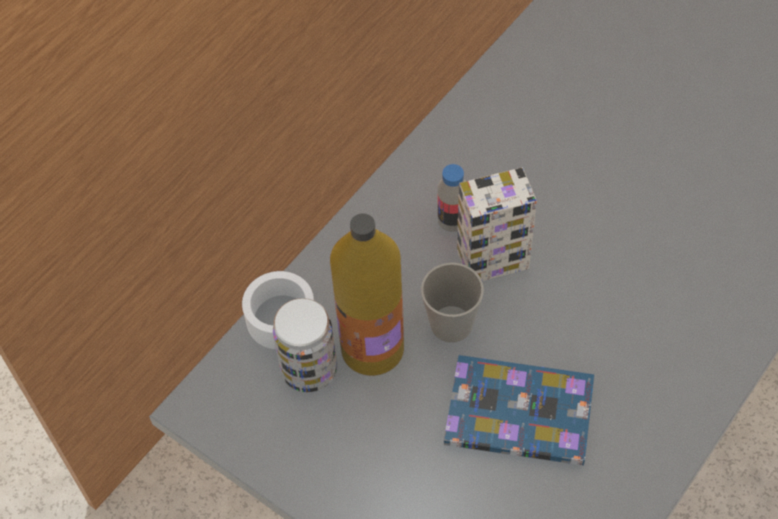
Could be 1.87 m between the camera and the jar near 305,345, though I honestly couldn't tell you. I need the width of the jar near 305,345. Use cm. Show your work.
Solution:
Depth ≈ 172.5 cm
Edges: (276, 349), (333, 341)
Span in the image = √((333 - 276)² + (349 - 341)²) = 58 px
Focal length ≈ 1330 px
Physical span = depth · span in the image / focal length = 172.5 · 58 / 1330 = 7.5 cm
